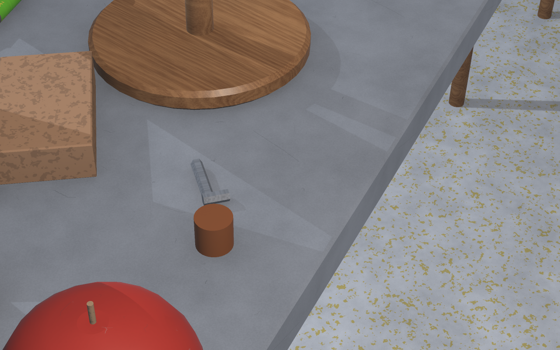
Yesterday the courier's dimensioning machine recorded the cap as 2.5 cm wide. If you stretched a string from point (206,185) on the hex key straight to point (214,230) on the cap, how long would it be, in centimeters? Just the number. 6.5
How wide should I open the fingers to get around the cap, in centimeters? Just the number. 2.5
